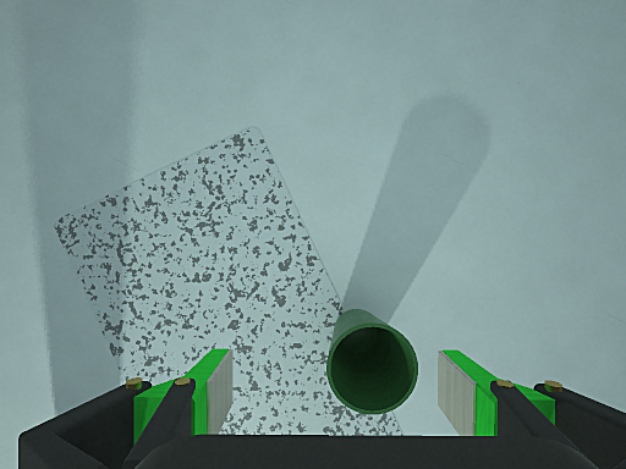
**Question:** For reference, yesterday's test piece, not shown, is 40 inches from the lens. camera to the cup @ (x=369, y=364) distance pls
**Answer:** Approximately 11.7 inches

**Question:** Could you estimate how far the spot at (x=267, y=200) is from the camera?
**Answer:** Approximately 13 inches

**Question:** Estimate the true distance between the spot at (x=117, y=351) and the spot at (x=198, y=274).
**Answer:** Approximately 4.6 inches

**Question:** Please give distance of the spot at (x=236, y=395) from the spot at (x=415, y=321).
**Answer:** Approximately 7.9 inches

